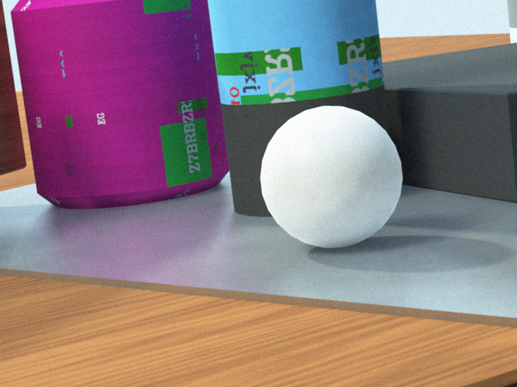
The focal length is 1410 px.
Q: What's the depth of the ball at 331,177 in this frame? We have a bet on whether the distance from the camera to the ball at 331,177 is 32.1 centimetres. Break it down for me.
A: Physical span: about 4.2 cm
Endpoints: (281, 226), (381, 127)
Span in the image = sqrt((381 - 281)^2 + (226 - 127)^2) = 141 px
Distance from the camera = focal length * physical span / span in the image = 1410 * 4.2 / 141 = 42.0 cm
